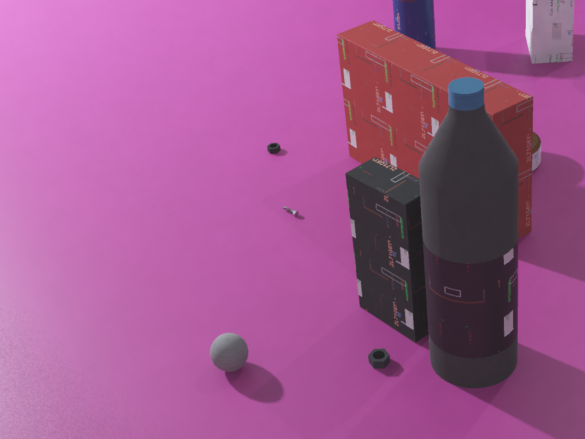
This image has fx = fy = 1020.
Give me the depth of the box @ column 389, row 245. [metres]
1.02
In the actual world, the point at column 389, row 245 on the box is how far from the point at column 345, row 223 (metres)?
0.24
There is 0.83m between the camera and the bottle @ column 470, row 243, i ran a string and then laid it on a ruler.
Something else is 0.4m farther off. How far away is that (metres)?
1.23
